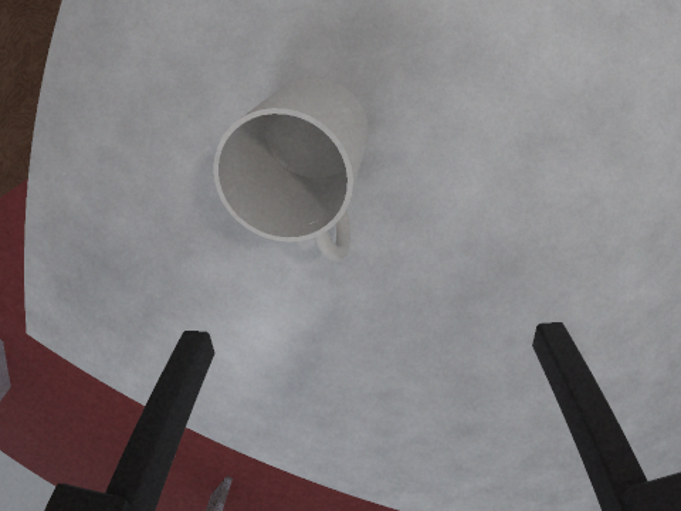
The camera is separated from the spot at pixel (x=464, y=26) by 10 inches.
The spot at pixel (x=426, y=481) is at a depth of 21.7 inches.
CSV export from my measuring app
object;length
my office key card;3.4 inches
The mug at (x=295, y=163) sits 12.7 inches from the camera.
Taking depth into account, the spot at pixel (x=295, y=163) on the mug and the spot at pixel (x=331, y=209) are 3.1 inches apart.
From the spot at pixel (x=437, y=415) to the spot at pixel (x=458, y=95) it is 13.6 inches.
